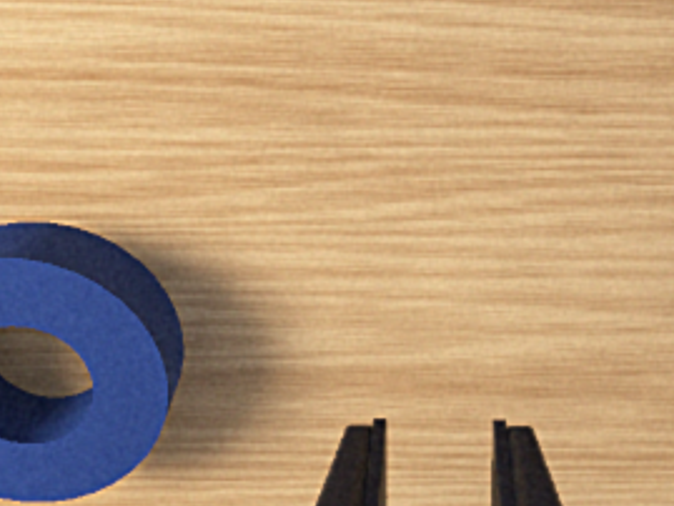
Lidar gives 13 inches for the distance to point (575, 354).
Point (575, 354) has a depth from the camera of 13 inches.
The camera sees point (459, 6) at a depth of 11 inches.
